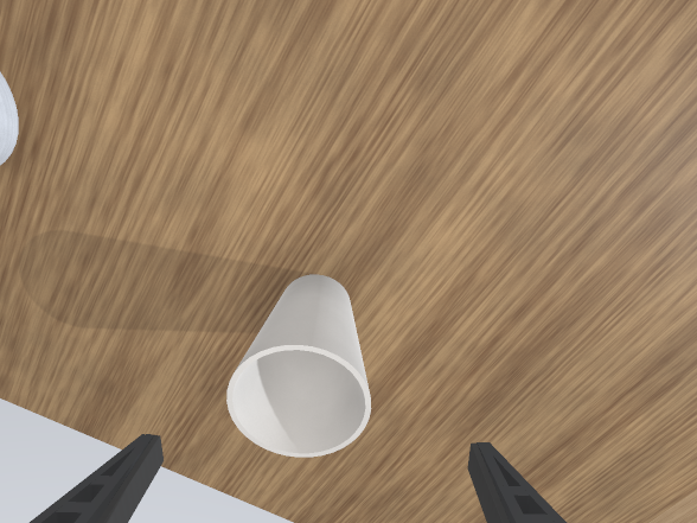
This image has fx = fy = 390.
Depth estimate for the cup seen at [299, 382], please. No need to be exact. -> Its depth is about 0.26 m.
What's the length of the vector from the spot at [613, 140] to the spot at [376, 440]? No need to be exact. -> Roughly 0.29 m.
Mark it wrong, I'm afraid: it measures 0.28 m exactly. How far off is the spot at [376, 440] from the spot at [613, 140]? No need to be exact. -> According to the information above, 0.28 m.
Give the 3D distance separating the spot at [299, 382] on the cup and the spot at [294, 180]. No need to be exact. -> I get 0.13 m.
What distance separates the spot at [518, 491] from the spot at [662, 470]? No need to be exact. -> Straight line: 0.35 m.
